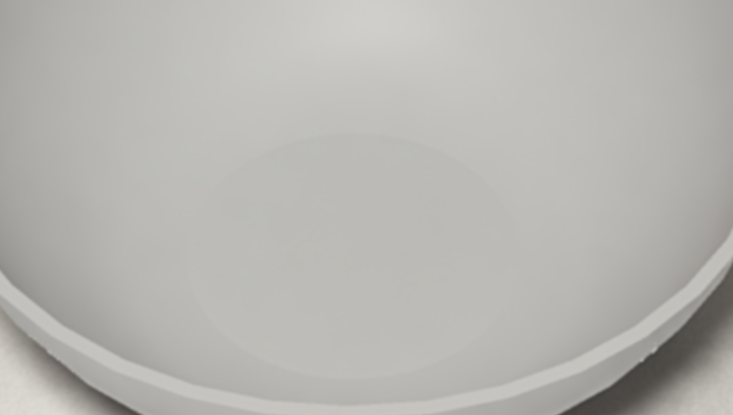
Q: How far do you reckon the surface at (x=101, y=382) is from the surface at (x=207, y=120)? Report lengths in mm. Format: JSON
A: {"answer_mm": 106}
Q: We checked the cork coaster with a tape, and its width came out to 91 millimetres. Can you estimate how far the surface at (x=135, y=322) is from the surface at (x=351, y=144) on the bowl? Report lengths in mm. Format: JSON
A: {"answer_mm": 65}
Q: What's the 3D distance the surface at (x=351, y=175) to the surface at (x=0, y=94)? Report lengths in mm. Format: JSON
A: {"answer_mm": 73}
